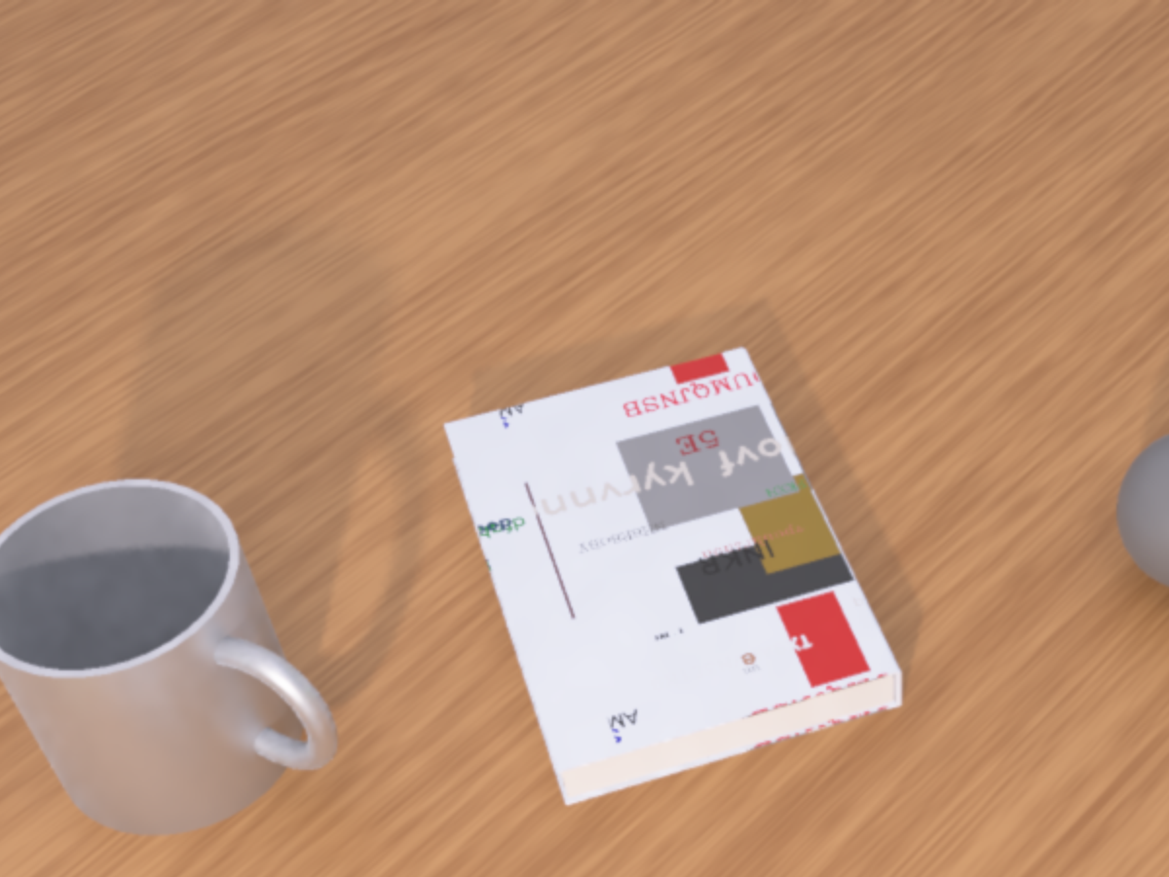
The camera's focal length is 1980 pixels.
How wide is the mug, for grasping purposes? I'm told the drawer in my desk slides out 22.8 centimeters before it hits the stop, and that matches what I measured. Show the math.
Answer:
Depth ≈ 66.4 cm
Opposite edges: (26, 718), (260, 594)
Size in pixels = √((260 − 26)² + (718 − 594)²) = 265 px
Physical size = depth × size in pixels / focal length = 66.4 × 265 / 1980 = 8.9 cm
